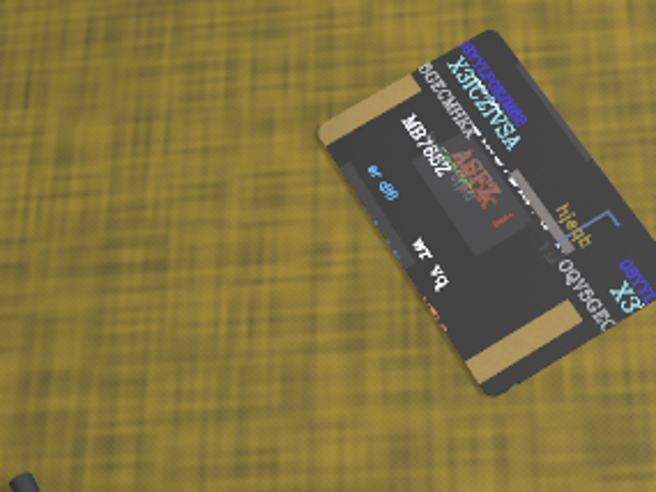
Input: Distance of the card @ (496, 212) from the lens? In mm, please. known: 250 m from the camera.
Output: Roughly 249mm. The 250 m figure must have the wrong number or unit.
